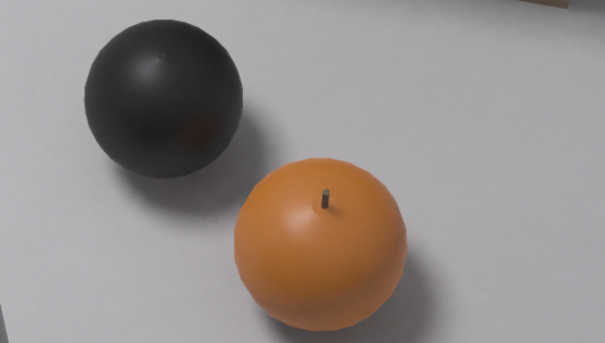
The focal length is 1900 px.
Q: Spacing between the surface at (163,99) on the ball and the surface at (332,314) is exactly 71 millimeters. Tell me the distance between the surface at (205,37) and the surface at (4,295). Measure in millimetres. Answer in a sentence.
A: The straight-line distance between the surface at (205,37) and the surface at (4,295) is 88 millimeters.
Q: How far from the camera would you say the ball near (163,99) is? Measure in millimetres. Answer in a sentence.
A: The distance between the lens and the ball near (163,99) is 493 millimeters.
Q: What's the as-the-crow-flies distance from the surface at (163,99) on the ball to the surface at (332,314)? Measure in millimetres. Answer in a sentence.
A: A string stretched from the surface at (163,99) on the ball to the surface at (332,314) would measure 71 millimeters.
